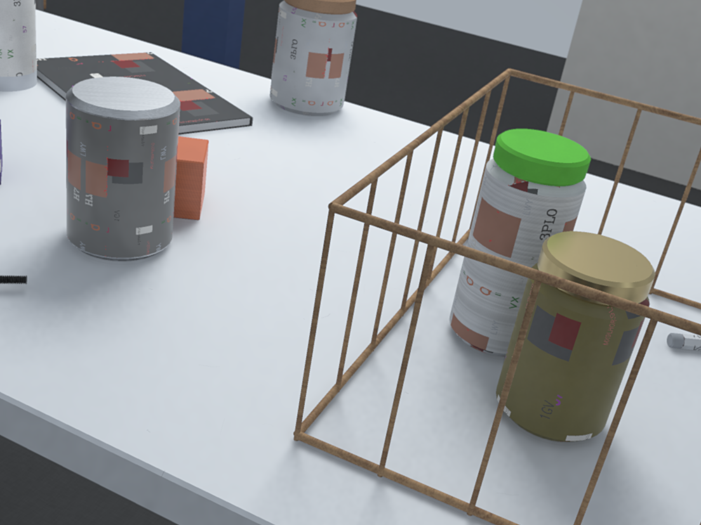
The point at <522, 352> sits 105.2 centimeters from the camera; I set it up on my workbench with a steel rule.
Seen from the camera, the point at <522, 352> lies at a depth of 105.2 centimeters.
